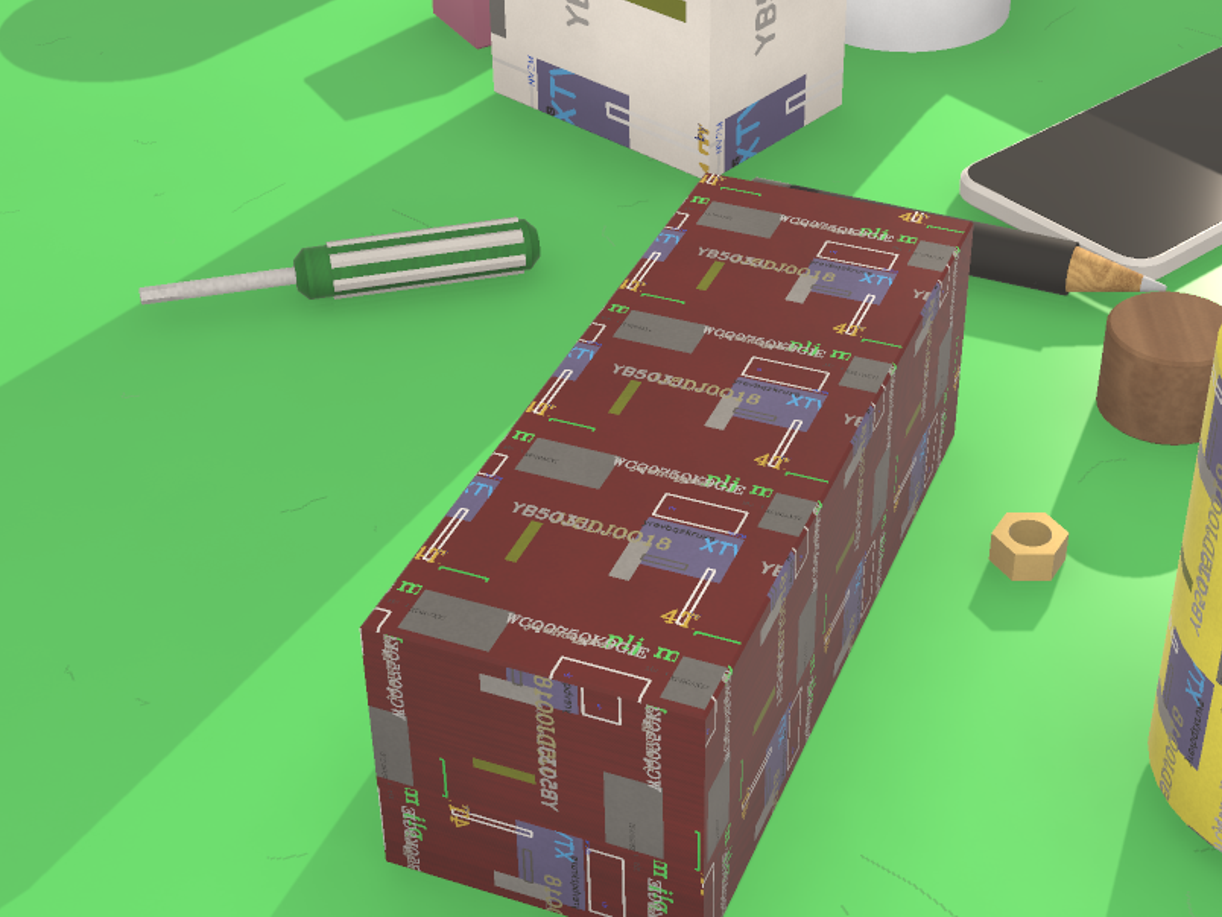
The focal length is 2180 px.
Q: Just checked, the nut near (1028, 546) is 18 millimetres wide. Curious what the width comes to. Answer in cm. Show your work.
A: Real span = 1.8 cm (your figure)
No estimate is needed, so the answer is 1.8 cm.
